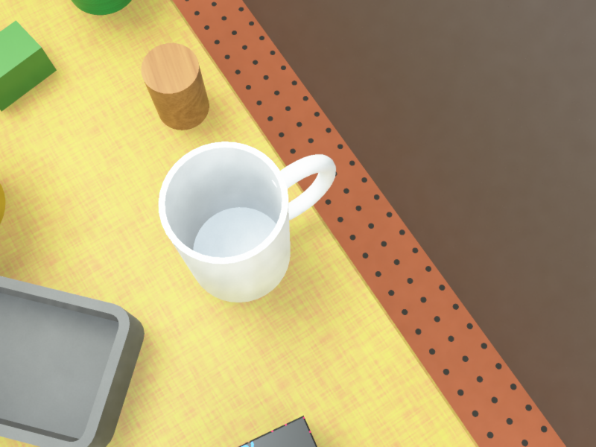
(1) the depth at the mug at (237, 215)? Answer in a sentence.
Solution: It's roughly 423mm from the lens.
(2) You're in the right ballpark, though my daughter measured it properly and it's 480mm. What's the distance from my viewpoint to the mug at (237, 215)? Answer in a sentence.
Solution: The stated value is 480mm.
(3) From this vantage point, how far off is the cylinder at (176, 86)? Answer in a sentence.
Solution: The camera is 454mm from the cylinder at (176, 86).
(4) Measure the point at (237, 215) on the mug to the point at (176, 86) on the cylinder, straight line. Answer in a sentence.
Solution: I get 102mm.
